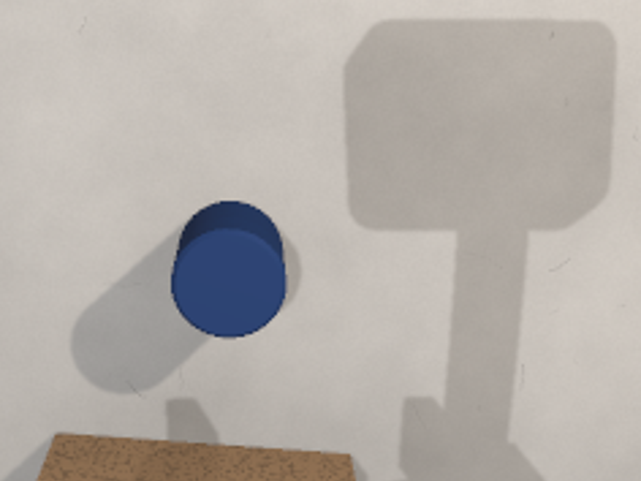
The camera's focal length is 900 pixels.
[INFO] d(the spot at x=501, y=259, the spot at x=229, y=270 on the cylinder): 8.1 centimeters
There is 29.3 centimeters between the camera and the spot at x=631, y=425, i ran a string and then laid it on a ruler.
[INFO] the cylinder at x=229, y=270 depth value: 23.5 centimeters
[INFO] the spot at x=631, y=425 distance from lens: 29.3 centimeters
